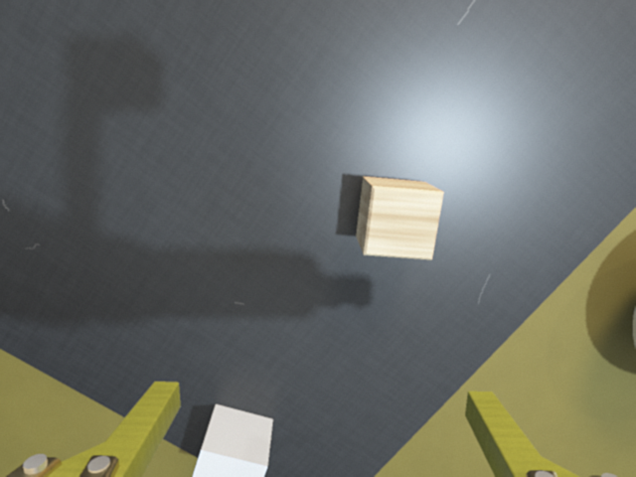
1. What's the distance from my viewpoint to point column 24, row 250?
19.9 cm
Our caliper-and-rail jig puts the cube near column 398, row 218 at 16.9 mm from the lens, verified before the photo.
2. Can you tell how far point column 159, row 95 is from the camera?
18.1 cm
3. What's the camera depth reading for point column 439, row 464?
24.3 cm
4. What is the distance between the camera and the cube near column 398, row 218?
16.9 mm can't be right. It looks like about 16.9 cm.
